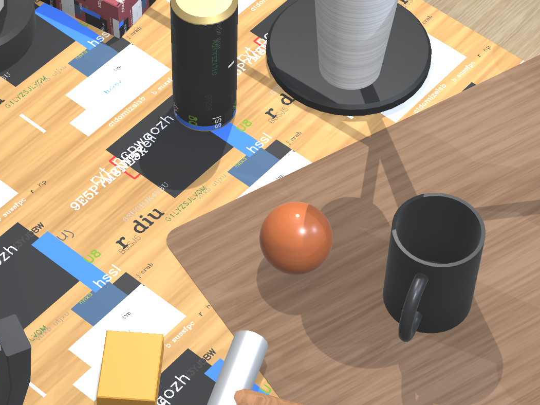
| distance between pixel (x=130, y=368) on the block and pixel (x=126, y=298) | 8.2 cm |
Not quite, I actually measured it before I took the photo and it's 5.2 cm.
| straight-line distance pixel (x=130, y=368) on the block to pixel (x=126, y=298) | 5.2 cm |
